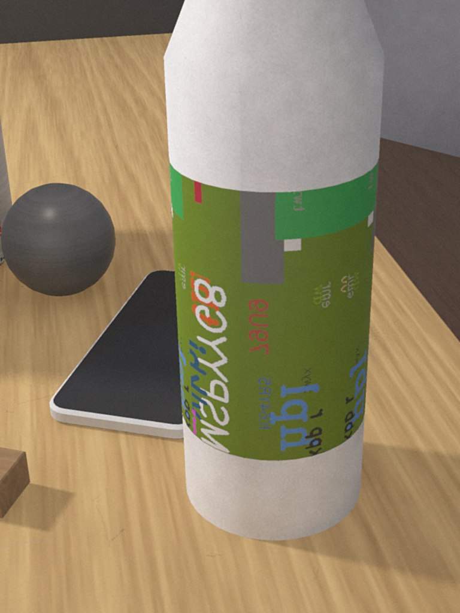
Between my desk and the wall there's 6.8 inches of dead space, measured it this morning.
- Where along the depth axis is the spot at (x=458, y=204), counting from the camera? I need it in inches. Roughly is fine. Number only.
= 99
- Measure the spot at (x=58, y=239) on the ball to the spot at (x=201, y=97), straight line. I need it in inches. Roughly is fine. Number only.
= 10
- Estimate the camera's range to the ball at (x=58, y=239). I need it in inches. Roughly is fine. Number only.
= 21
